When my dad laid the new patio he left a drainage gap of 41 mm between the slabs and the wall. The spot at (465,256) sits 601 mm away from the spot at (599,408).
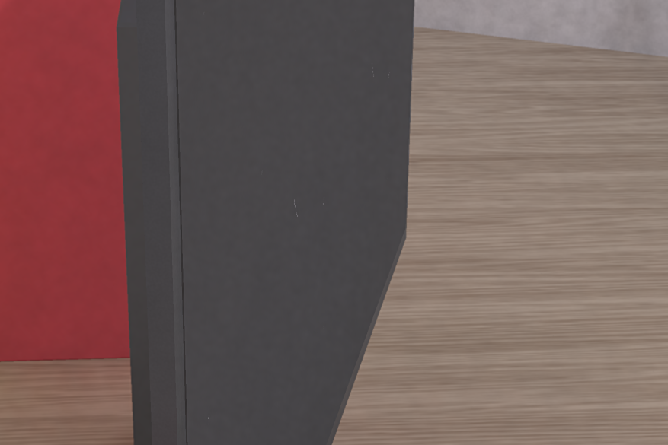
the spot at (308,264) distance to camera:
641 mm
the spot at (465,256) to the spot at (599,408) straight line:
601 mm
